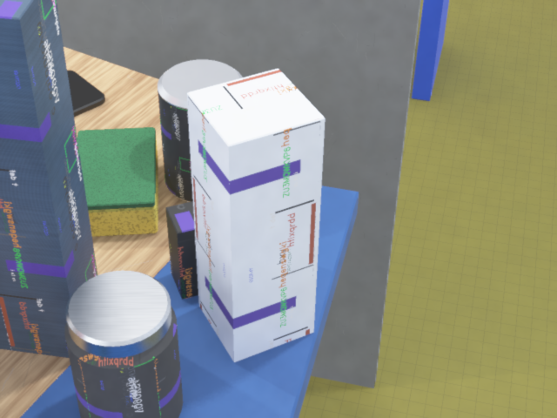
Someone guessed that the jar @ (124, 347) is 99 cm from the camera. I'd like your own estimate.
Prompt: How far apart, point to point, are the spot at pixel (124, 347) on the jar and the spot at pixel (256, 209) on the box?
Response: 12.5 cm.

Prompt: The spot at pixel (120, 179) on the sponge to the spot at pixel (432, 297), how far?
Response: 97.8 cm.

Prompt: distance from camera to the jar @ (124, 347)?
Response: 61.3 cm.

